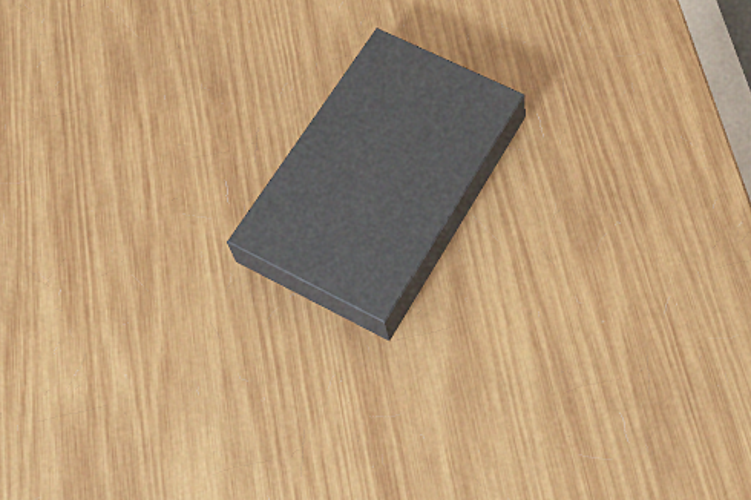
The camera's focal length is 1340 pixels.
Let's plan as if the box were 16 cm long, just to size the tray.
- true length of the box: 14.3 cm
